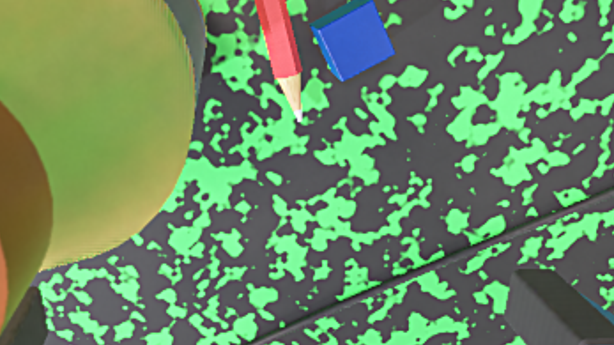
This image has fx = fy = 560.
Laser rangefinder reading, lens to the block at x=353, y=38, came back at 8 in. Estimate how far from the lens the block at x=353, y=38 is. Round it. Based on your figure, 8 in.
